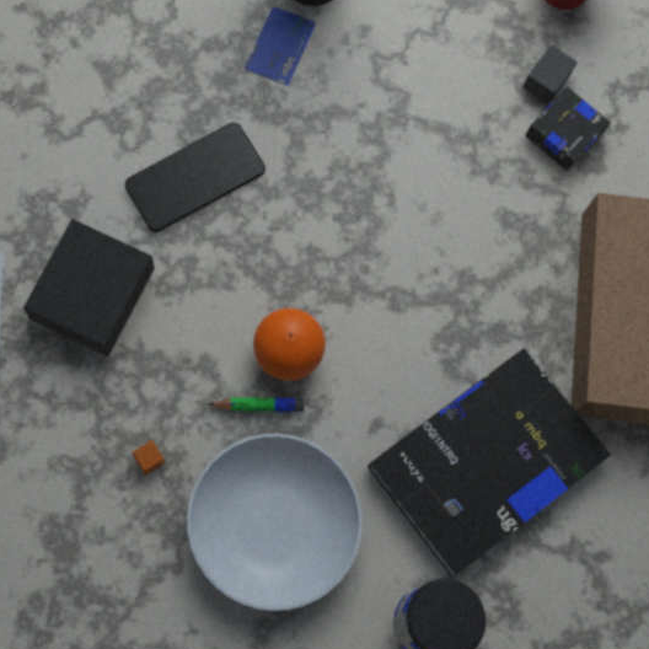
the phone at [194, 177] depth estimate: 146 centimeters.
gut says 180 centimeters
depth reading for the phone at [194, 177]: 146 centimeters.
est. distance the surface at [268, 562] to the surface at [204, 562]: 7 centimeters.
